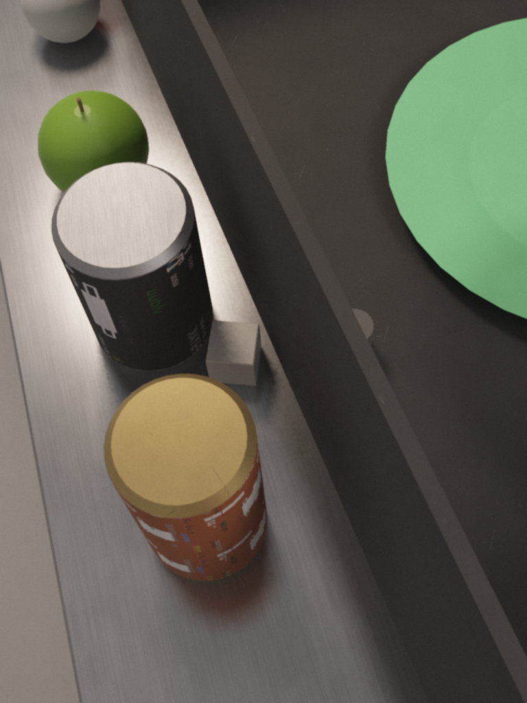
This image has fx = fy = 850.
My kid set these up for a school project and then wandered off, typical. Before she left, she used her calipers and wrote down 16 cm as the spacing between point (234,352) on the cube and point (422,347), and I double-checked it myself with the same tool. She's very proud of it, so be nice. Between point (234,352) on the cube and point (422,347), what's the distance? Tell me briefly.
16 cm
